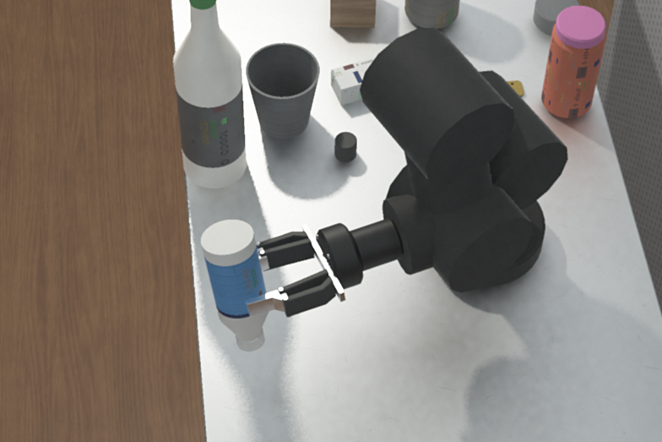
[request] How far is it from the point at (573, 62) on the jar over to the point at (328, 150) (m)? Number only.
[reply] 0.31
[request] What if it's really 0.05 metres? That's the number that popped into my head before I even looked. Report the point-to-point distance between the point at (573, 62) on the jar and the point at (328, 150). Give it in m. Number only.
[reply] 0.31
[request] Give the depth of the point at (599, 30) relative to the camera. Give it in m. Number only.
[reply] 1.89
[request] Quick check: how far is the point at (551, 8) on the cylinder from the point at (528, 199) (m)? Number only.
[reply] 0.41
